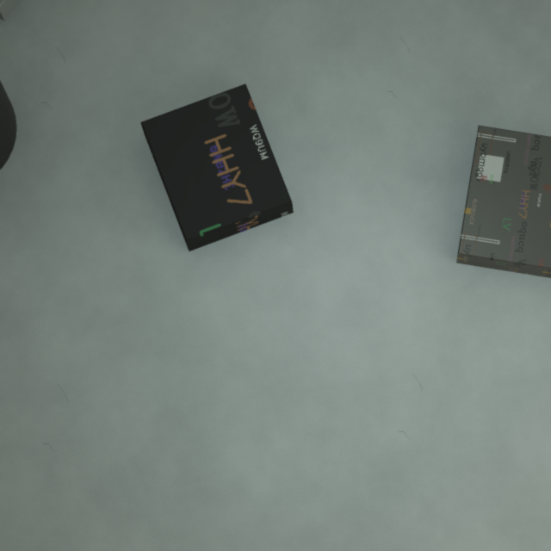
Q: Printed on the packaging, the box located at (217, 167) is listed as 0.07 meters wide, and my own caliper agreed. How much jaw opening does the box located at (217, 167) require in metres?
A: 0.07 meters.
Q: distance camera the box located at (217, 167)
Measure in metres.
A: 1.61 meters.
